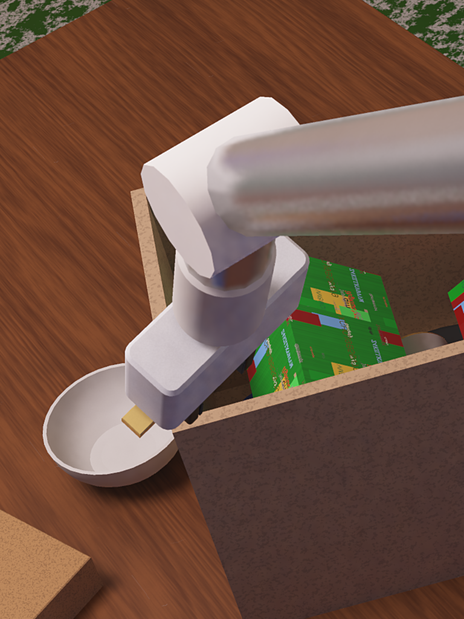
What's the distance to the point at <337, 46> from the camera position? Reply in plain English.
1775 millimeters, roughly.
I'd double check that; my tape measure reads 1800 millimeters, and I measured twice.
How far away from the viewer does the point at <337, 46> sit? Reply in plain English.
The depth is 1800 millimeters.
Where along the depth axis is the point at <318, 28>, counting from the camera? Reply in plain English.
Depth: 1832 millimeters.
